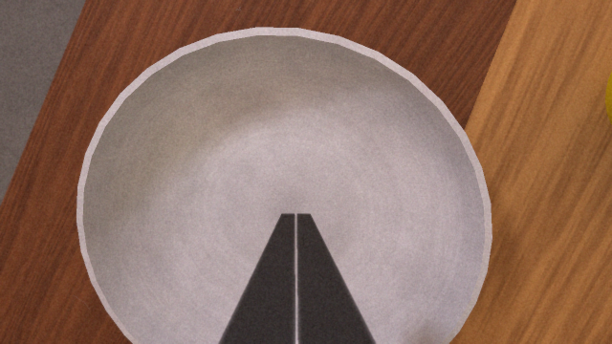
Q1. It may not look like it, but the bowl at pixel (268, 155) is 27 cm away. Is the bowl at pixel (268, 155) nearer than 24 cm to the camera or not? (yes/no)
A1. no

